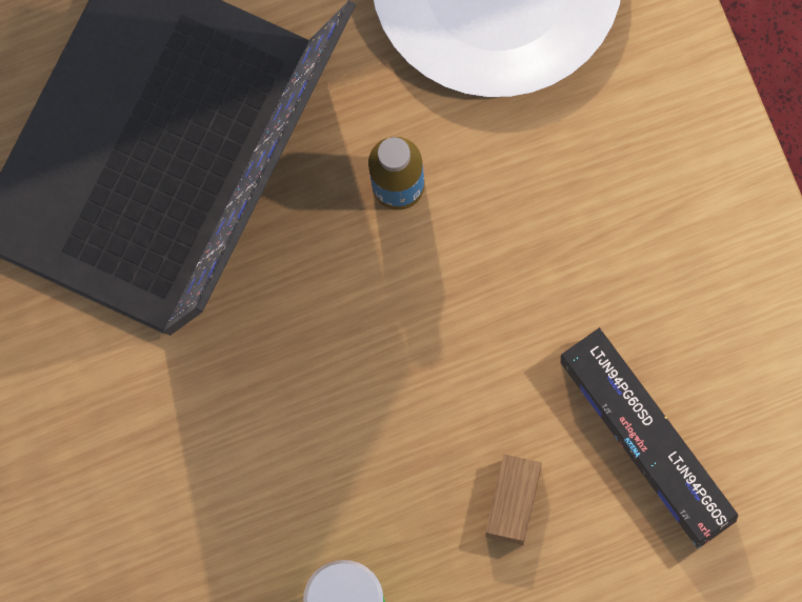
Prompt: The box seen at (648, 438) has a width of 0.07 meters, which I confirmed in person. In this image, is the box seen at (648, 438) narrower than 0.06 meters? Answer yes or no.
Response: No.

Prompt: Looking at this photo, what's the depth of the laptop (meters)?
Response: 4.96

